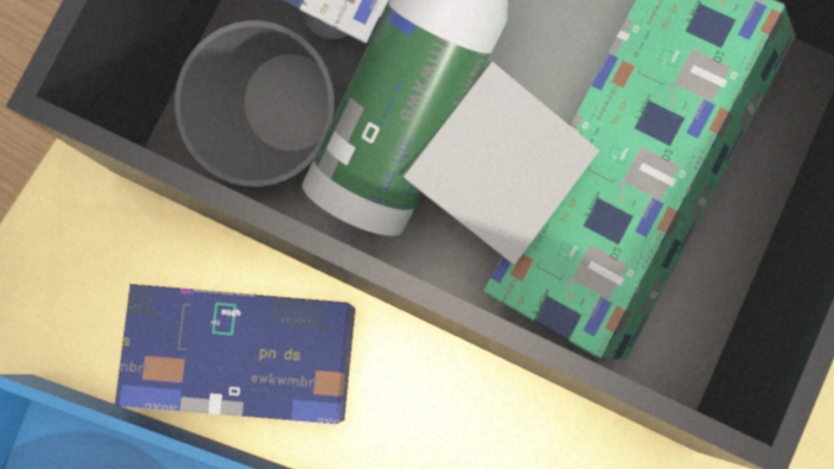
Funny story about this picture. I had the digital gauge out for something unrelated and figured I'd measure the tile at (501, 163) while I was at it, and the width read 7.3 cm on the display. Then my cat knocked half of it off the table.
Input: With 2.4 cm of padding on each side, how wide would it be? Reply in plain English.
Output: That would be 12.1 cm.
